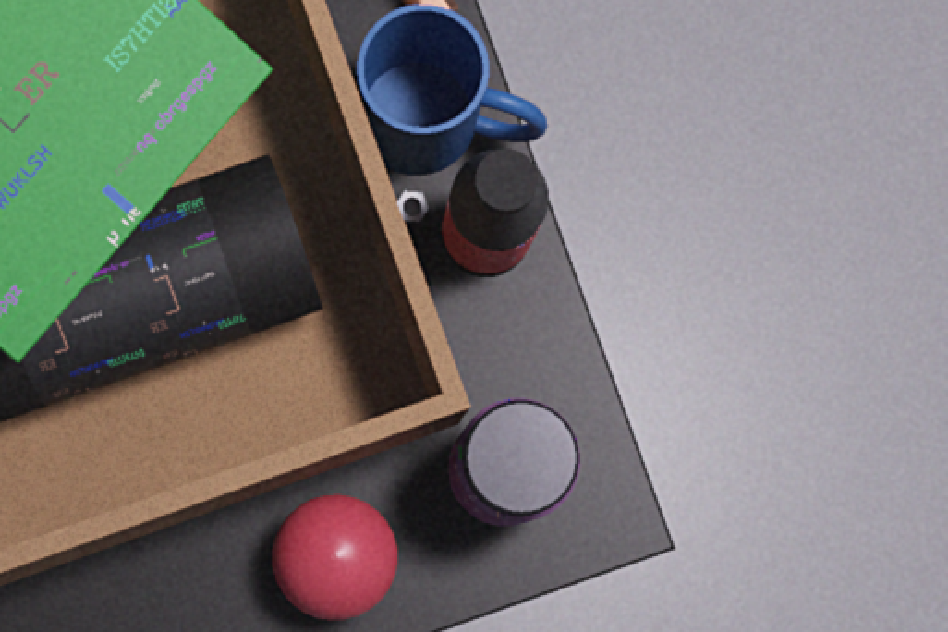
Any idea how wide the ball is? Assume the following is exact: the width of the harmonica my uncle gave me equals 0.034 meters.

~0.065 meters.

